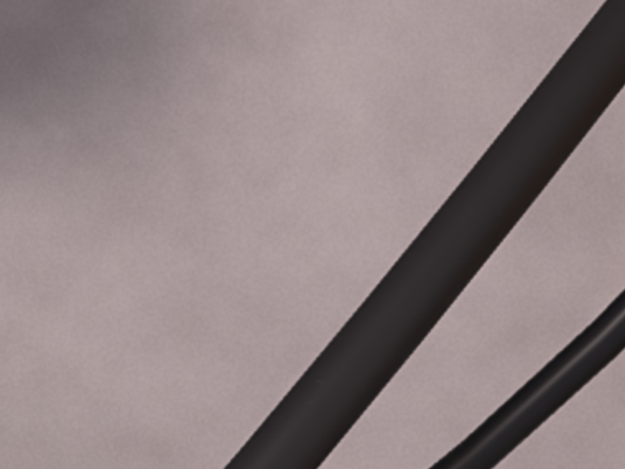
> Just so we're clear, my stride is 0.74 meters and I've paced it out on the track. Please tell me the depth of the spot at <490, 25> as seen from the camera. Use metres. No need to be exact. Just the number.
0.47
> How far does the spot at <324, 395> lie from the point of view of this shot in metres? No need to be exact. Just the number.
0.27
